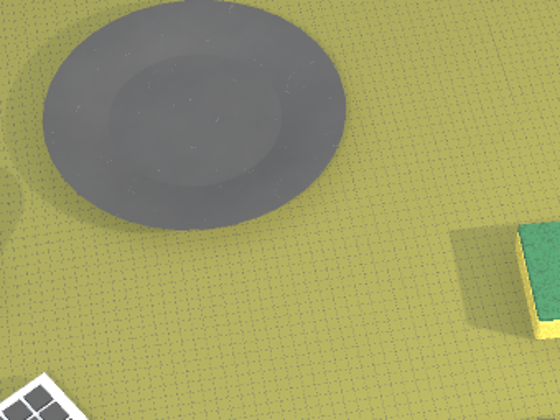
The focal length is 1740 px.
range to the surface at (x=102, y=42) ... 149 cm
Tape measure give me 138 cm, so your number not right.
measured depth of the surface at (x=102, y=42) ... 138 cm
